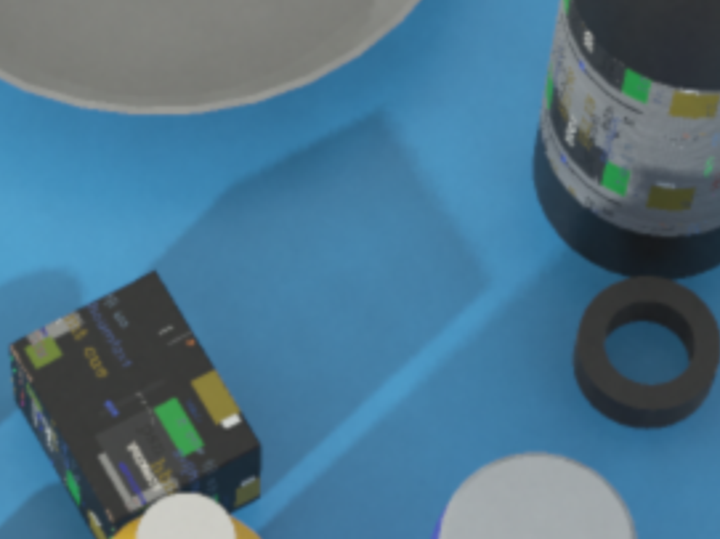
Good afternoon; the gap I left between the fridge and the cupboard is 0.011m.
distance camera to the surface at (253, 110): 1.5m.
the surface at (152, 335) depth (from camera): 1.4m.
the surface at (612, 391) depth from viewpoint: 1.4m.
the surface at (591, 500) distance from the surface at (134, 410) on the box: 0.2m.
